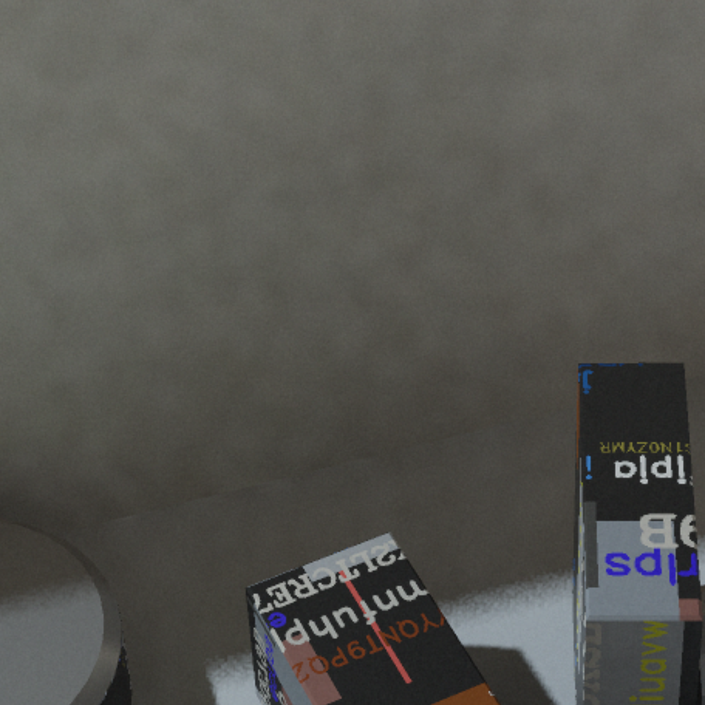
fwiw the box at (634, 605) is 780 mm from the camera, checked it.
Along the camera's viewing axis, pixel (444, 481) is 973 mm out.
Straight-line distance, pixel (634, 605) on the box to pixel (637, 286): 207 mm.
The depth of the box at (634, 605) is 780 mm.
